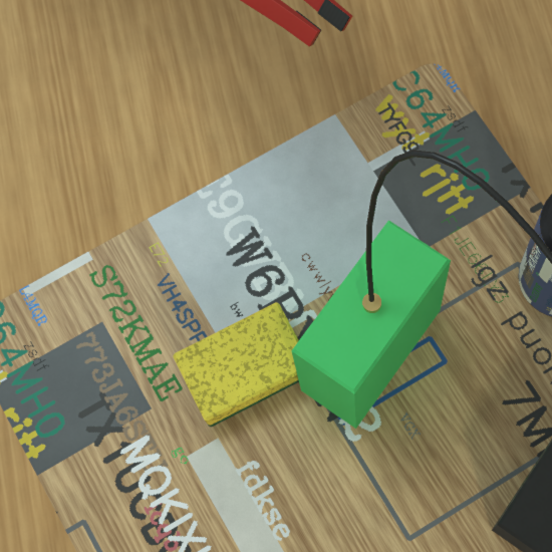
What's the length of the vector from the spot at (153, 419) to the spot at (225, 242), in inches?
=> roughly 6 inches
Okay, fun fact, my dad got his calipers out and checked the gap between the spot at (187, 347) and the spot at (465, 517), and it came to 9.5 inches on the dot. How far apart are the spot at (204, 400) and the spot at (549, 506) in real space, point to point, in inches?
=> roughly 10.2 inches
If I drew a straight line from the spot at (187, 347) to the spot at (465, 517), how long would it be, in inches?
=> 9.5 inches
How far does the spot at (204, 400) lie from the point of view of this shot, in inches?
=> roughly 32.6 inches
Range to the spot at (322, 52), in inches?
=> roughly 37.2 inches
